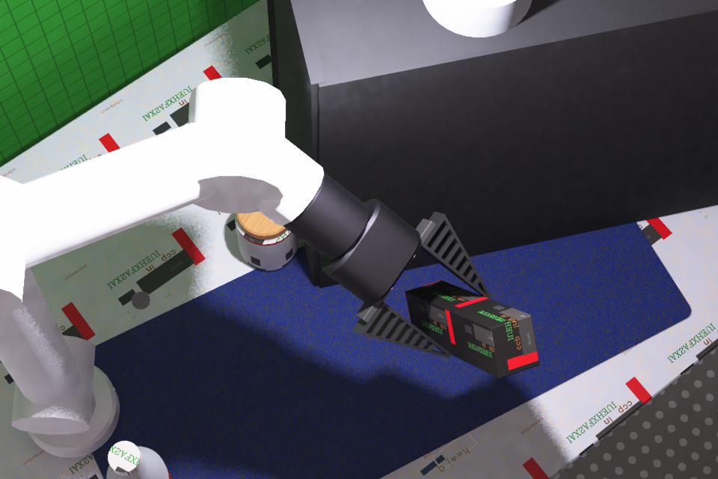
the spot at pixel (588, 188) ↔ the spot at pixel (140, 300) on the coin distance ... 528 mm
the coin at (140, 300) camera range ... 1568 mm
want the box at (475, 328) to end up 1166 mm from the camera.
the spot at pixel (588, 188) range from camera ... 1476 mm
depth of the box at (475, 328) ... 1151 mm
